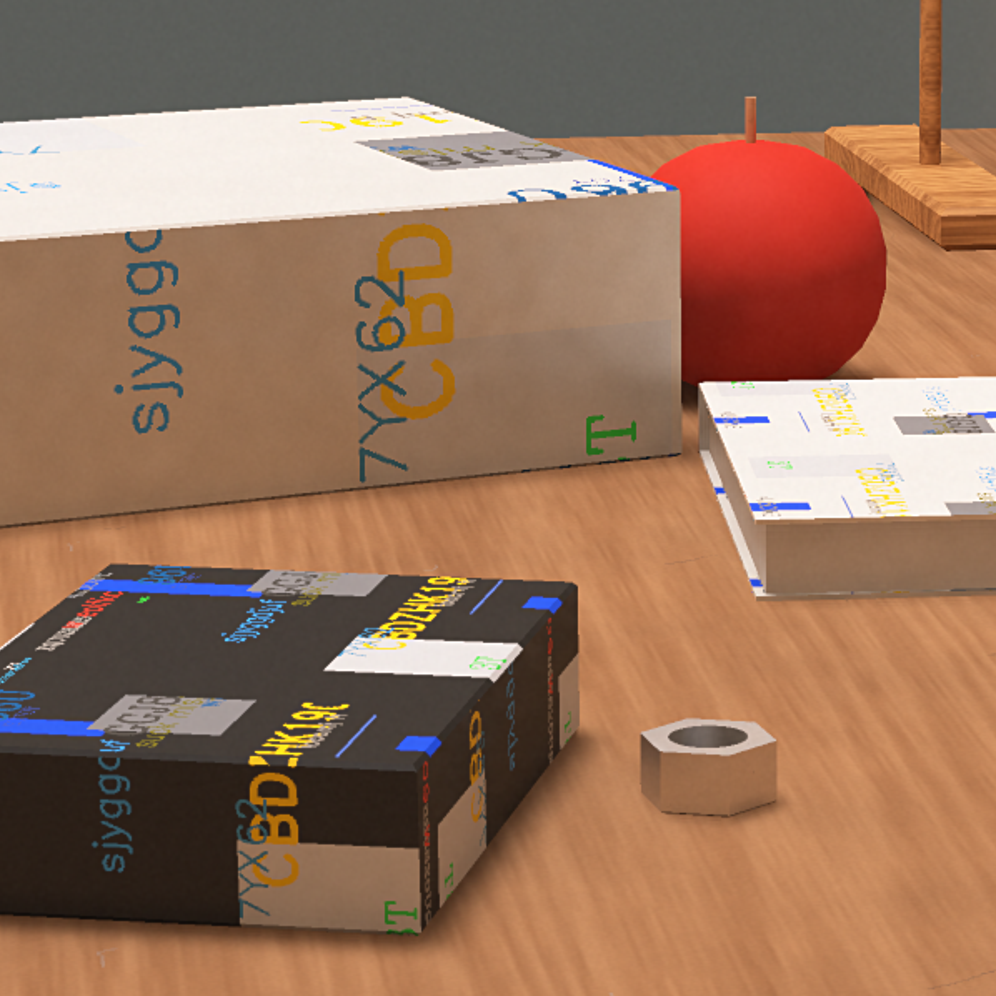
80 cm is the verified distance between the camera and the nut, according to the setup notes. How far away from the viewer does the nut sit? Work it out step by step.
Depth = 80.0 cm (your figure)
No estimate is needed, so the answer is 80.0 cm.
